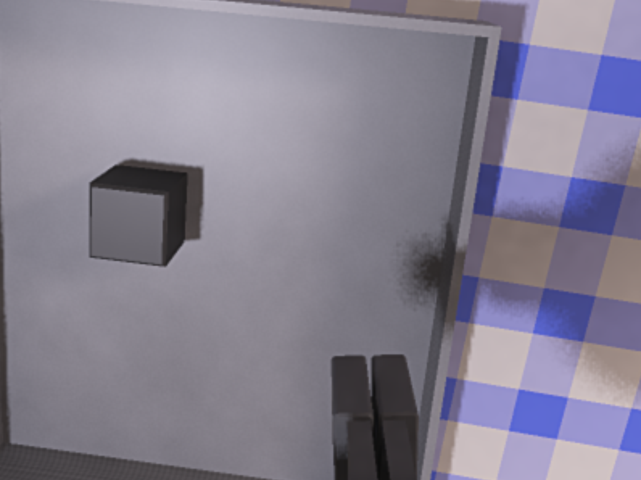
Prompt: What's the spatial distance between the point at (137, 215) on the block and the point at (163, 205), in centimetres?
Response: My estimate is 0.9 cm.

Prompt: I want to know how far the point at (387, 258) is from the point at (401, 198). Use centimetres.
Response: Estimated: 2.2 cm.

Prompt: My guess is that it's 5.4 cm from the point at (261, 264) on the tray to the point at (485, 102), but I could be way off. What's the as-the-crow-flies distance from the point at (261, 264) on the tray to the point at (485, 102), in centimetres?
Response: Just about 9.7 cm.

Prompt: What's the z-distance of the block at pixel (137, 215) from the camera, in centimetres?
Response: Looks like 22.4 cm.

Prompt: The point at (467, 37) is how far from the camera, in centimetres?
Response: 22.1 cm, roughly.

